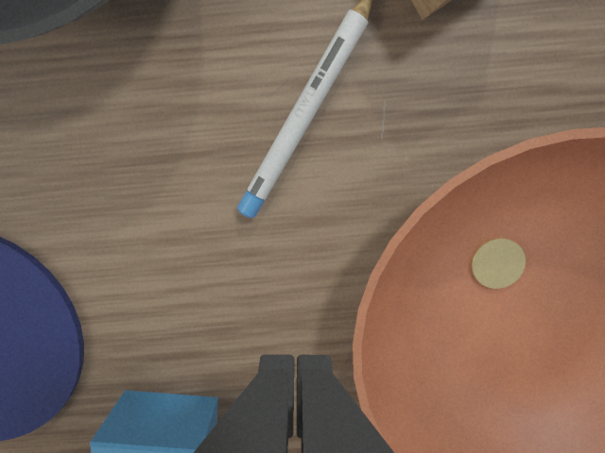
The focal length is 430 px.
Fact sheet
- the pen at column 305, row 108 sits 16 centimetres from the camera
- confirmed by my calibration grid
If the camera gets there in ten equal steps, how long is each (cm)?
1.6 centimetres.
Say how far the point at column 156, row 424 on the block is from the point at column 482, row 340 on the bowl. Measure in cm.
About 14.1 centimetres.
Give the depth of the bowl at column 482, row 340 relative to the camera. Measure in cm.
About 18.6 centimetres.
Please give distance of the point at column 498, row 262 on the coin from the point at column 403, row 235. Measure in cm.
About 5.9 centimetres.
